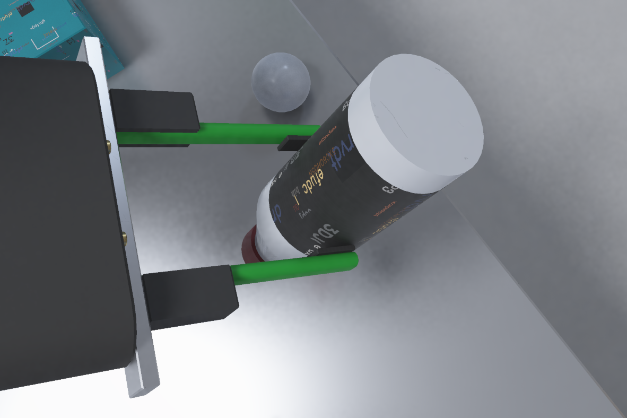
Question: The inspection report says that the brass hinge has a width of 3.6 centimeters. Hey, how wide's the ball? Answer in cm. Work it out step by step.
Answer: Distance ≈ 46.8 cm
Endpoints: (251, 82), (310, 82)
Size in pixels = 310 - 251 = 59 px
Focal length ≈ 660 px
Physical size = distance · size in pixels / focal length = 46.8 · 59 / 660 = 4.2 cm
